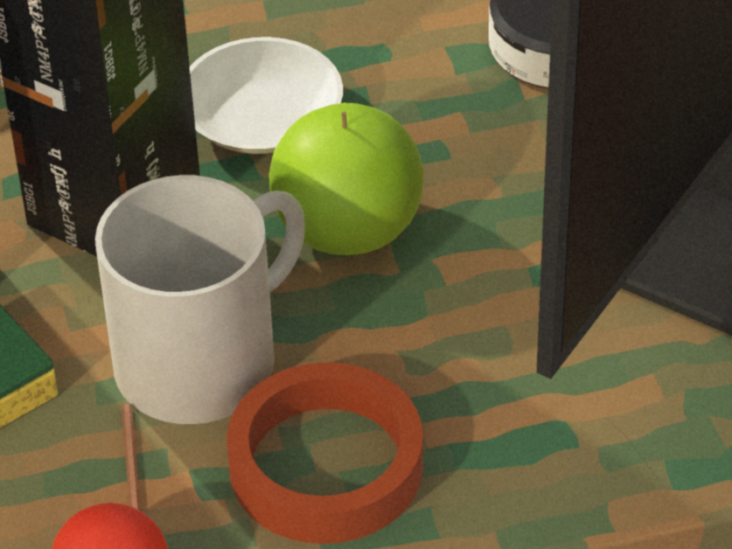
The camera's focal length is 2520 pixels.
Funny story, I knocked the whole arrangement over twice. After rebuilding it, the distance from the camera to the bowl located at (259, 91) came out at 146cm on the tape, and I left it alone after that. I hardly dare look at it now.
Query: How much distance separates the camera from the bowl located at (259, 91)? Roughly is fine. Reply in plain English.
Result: Along the camera's viewing axis, the bowl located at (259, 91) is 146cm out.
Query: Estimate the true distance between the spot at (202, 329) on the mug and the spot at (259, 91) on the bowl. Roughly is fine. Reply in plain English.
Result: The straight-line distance between the spot at (202, 329) on the mug and the spot at (259, 91) on the bowl is 26cm.
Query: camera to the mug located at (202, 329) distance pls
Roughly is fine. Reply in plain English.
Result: Measured from the camera, the mug located at (202, 329) is 124cm away.
